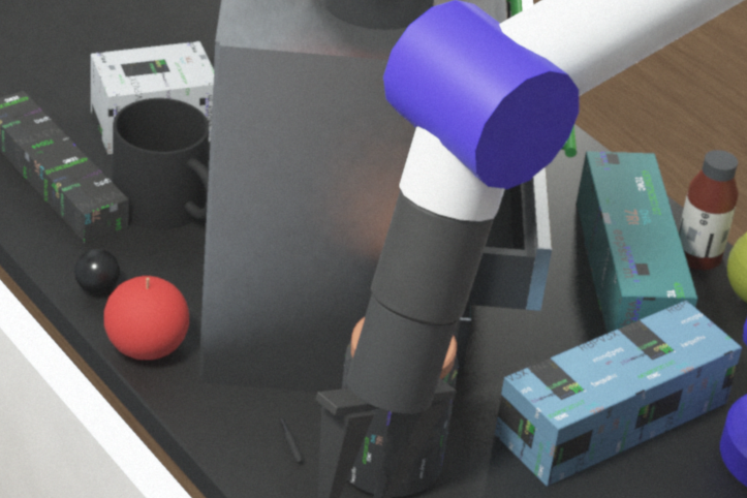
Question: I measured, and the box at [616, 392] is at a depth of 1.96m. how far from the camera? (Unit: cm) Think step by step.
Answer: Depth ≈ 196.0 cm (from the question)
So the depth is 196.0 cm.
